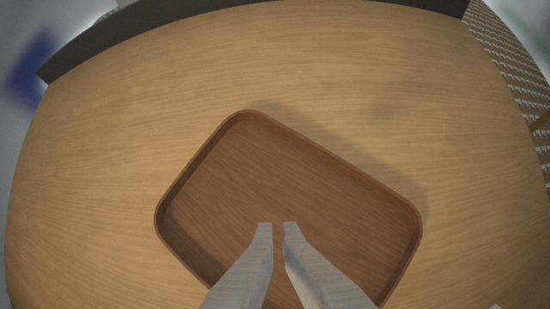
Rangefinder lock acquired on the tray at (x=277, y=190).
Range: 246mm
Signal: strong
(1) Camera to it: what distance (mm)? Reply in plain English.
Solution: That's given as 246mm.
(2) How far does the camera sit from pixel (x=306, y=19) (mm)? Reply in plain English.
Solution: The depth is 380mm.
